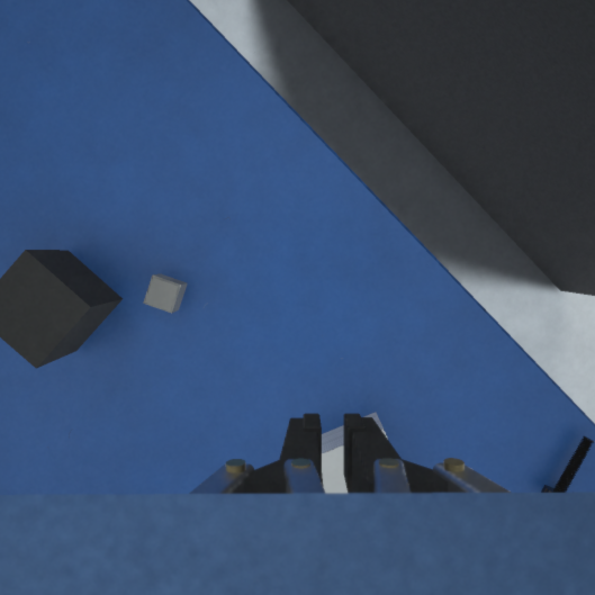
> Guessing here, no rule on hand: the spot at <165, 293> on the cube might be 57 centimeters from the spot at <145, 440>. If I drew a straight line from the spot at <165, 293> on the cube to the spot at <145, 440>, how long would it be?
11 centimeters.
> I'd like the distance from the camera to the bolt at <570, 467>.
33 centimeters.
